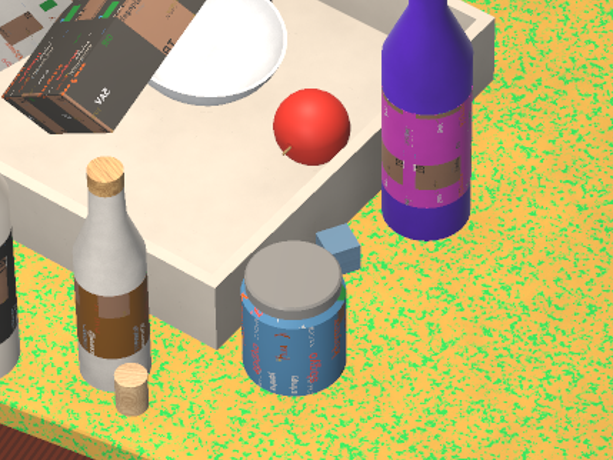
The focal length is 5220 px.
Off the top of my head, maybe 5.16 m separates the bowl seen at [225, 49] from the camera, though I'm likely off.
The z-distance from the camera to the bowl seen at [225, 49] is 4.56 m.
